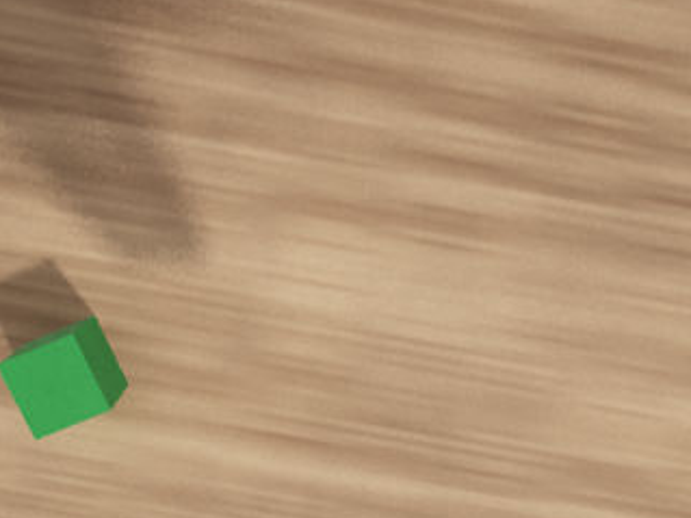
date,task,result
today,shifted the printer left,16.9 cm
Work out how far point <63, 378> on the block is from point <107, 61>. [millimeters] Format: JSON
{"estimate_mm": 72}
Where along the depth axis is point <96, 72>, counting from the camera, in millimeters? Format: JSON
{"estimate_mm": 180}
